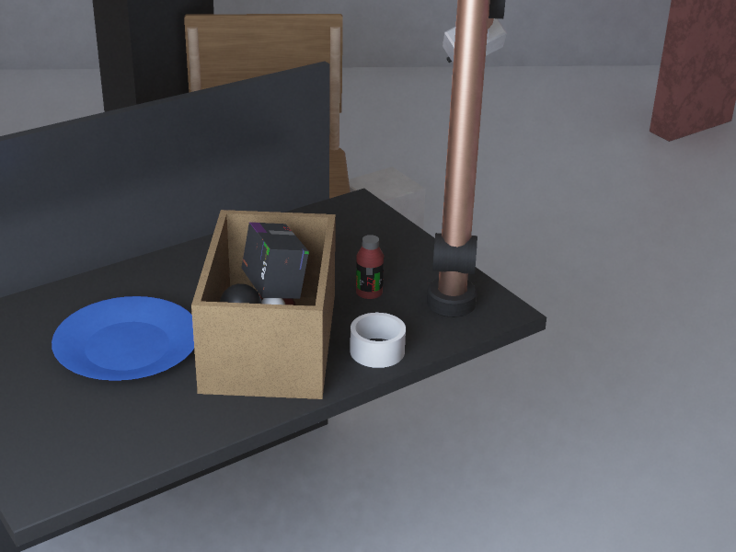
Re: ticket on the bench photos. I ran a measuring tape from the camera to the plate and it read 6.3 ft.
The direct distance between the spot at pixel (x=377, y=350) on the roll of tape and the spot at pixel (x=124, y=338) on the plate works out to 1.4 ft.
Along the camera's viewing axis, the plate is 6.3 ft out.
